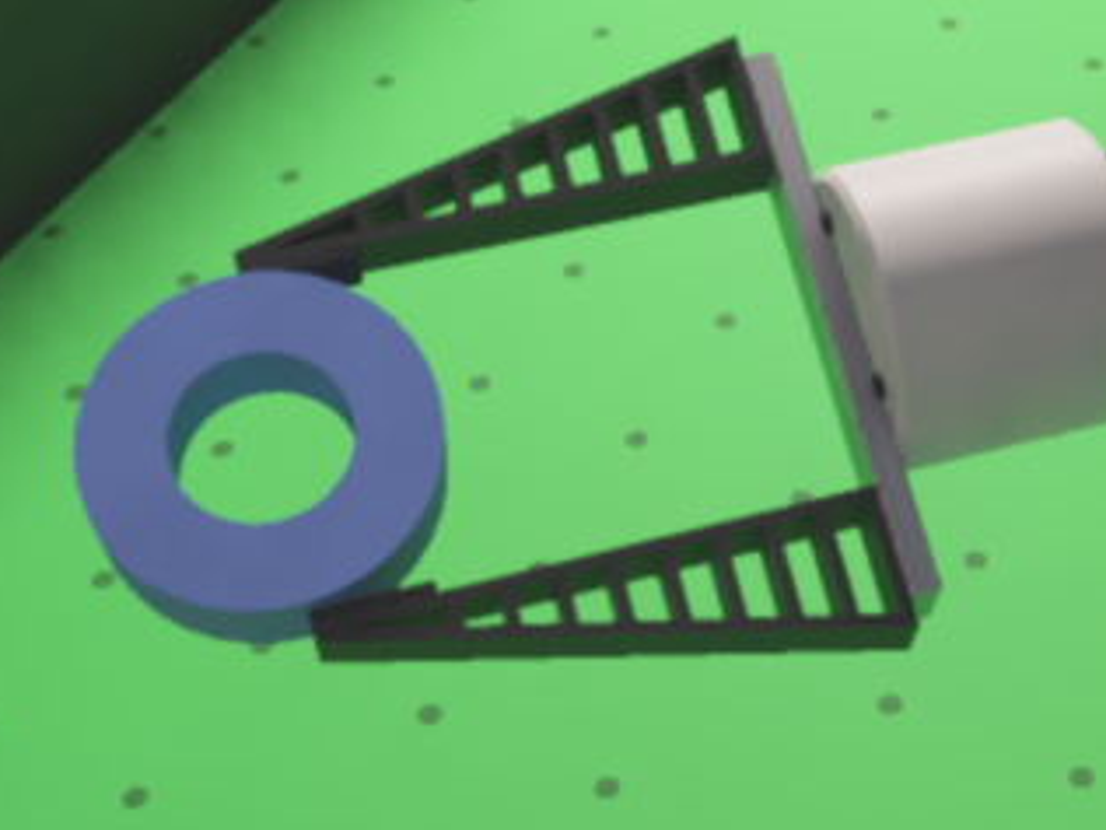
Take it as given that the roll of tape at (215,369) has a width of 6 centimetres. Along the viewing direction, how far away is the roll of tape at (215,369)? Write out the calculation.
Real size = 6.0 cm (as stated)
Endpoints: (75, 458), (446, 458)
Size in pixels = 446 - 75 = 371 px
Focal length ≈ 2490 px
Depth = focal length · real size / size in pixels = 2490 · 6.0 / 371 = 40.3 cm
